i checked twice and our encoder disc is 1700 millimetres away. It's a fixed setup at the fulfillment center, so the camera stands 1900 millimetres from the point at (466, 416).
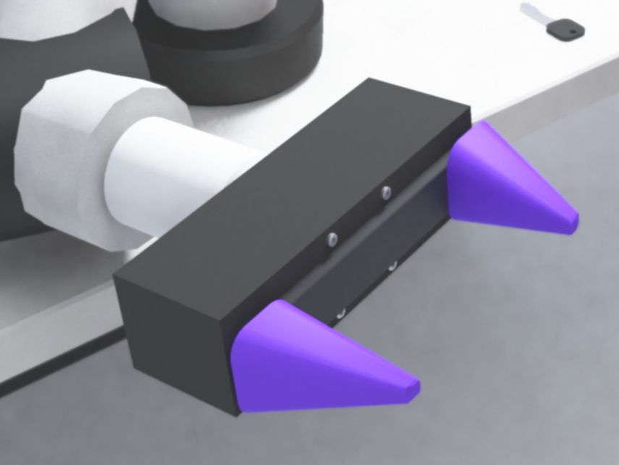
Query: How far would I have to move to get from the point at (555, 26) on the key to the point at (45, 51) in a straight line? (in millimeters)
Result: 399 mm
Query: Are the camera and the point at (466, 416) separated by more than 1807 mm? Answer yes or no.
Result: Yes
